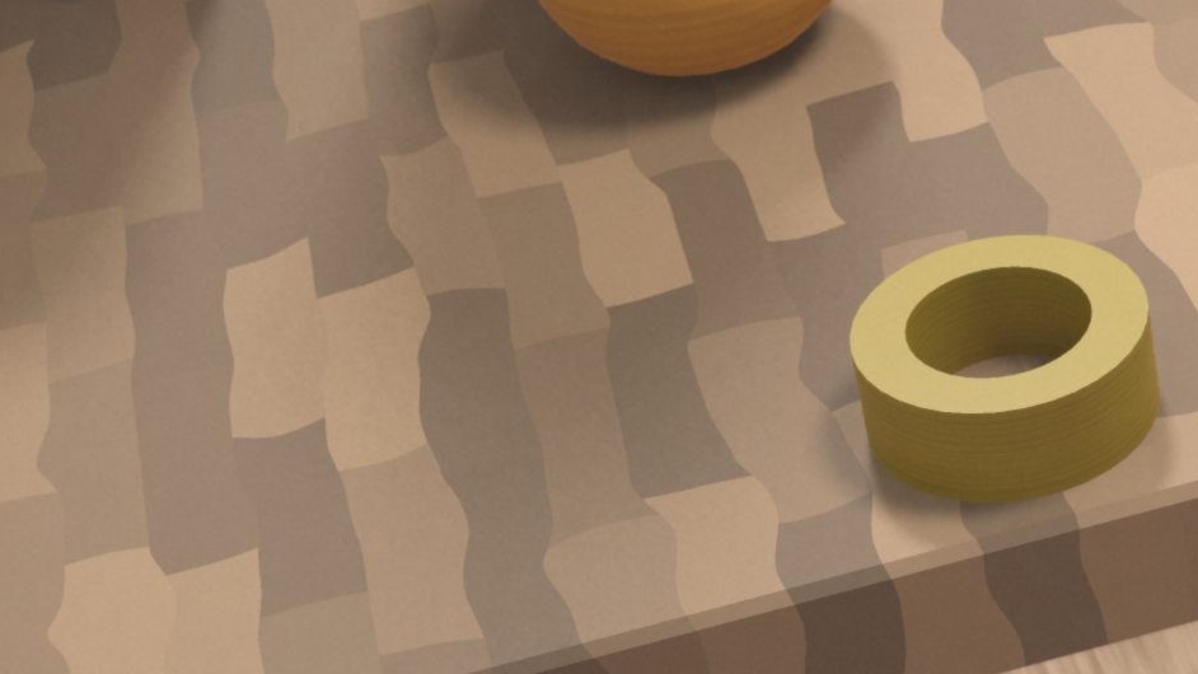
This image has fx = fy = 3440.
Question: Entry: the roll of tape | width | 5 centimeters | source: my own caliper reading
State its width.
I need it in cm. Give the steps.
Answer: True span = 5.0 cm (given)
Answer: 5.0 cm
